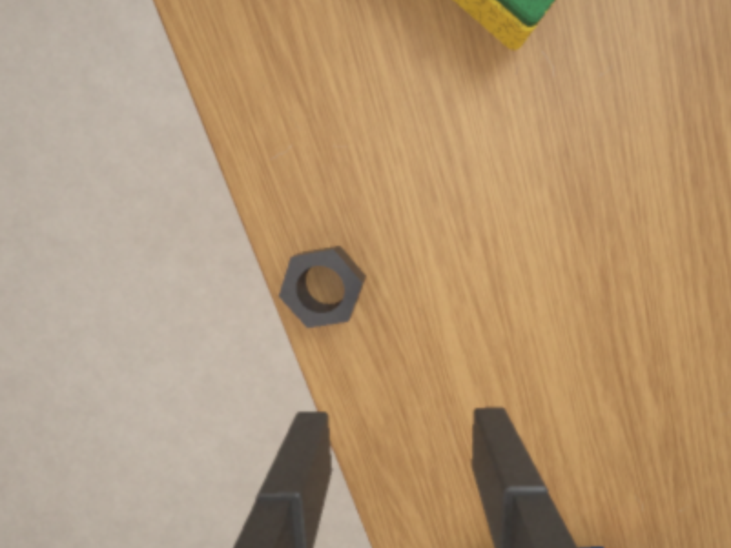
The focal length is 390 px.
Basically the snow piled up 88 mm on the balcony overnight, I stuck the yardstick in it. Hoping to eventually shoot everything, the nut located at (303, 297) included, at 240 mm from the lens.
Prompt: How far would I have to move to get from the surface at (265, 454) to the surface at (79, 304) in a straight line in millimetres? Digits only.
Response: 725

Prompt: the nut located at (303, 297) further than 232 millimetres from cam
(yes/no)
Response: No

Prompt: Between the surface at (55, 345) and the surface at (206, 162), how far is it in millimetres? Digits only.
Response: 755

